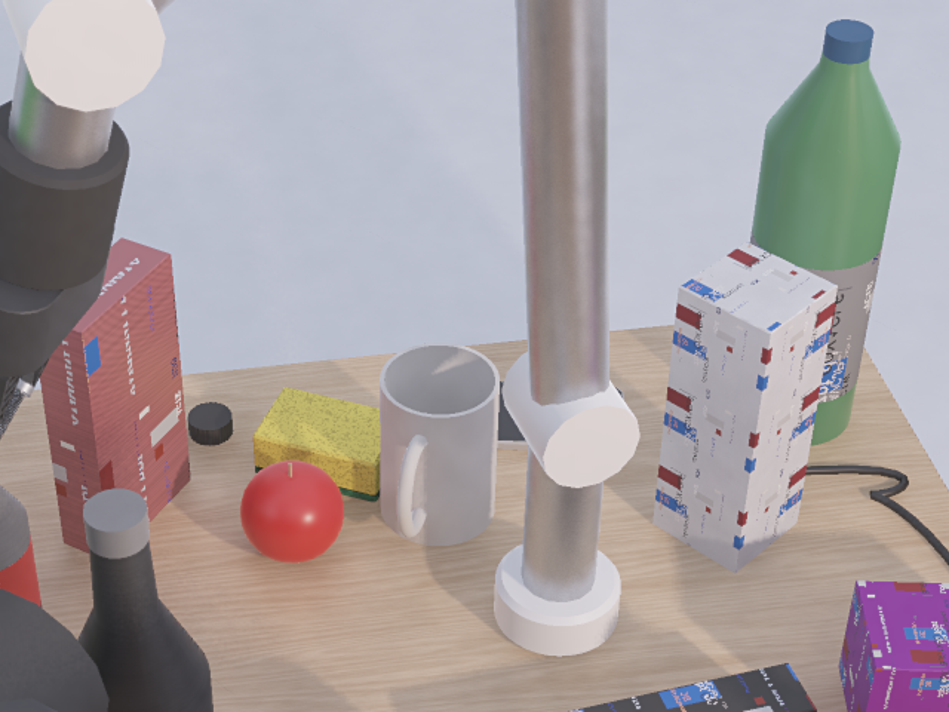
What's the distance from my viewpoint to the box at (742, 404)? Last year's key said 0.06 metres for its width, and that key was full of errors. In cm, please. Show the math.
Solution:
Actual size: about 9.7 cm
Edge pixels: (667, 395), (814, 420)
Size in pixels = sqrt((814 - 667)^2 + (420 - 395)^2) = 149 px
Focal length: about 1940 px
Depth = focal length * actual size / size in pixels = 1940 * 9.7 / 149 = 126.3 cm
